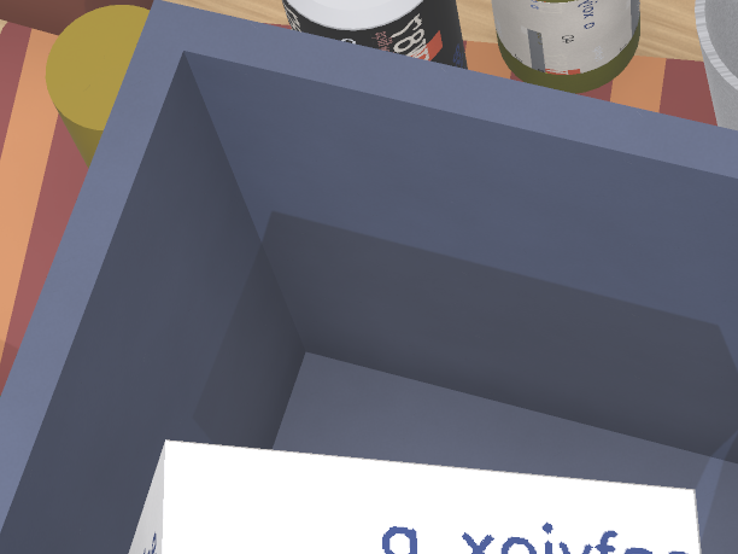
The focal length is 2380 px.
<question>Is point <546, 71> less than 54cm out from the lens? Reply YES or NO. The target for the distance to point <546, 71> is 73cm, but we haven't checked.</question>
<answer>NO.</answer>
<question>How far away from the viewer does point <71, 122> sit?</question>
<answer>76.7cm.</answer>
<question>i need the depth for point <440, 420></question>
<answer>79.9cm.</answer>
